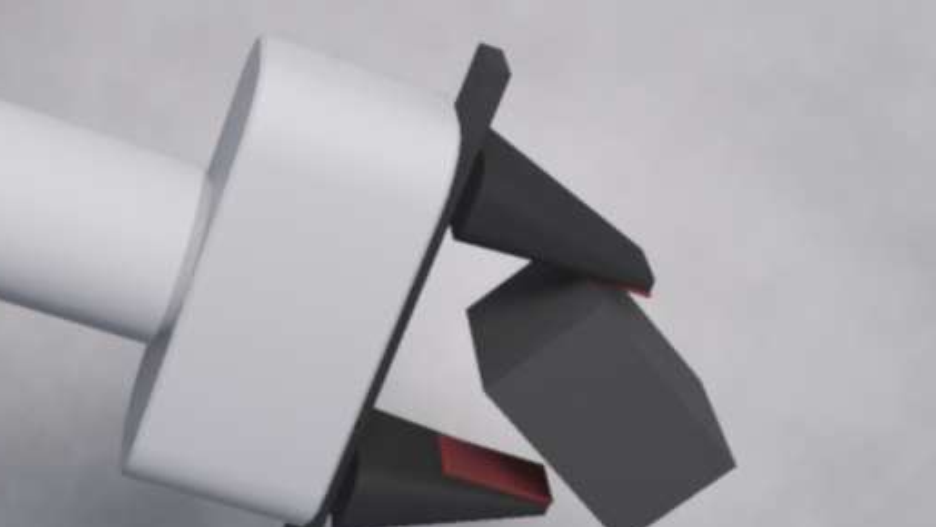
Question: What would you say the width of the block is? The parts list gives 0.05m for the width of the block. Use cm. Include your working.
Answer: Real size ≈ 5.0 cm (given)
So the width is 5.0 cm.
